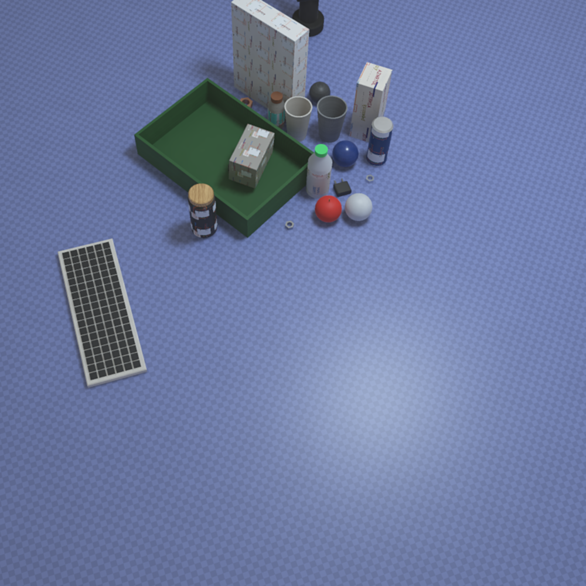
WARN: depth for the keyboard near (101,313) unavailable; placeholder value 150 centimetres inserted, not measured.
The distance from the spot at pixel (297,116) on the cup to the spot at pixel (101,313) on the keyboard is 68 centimetres.
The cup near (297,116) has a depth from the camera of 212 centimetres.
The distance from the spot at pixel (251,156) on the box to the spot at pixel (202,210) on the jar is 21 centimetres.
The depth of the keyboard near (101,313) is 193 centimetres.
